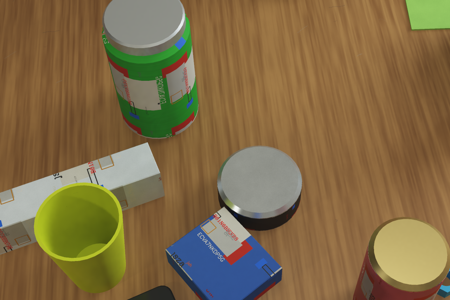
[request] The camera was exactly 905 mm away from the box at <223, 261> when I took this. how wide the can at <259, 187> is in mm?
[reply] 109 mm.
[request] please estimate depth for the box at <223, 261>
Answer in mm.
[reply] 905 mm.
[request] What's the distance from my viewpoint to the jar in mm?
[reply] 912 mm.
